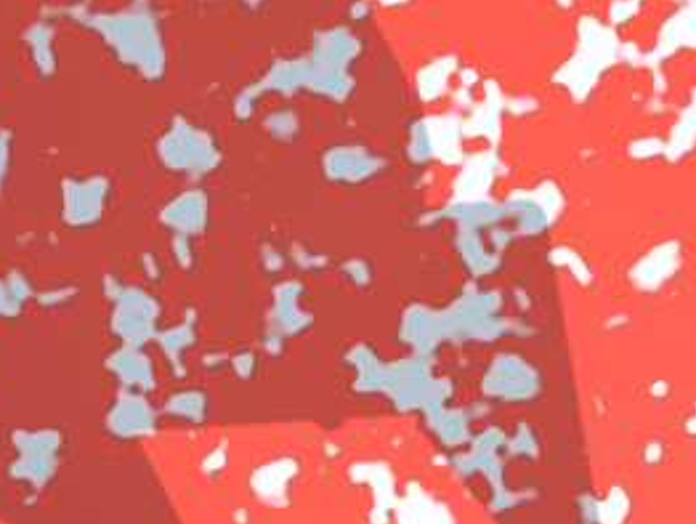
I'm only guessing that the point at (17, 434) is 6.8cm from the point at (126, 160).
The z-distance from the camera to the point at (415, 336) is 15cm.
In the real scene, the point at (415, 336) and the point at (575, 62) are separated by 4.9cm, point to point.
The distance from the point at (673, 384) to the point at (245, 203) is 7.3cm.
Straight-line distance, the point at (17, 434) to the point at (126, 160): 4.6cm.
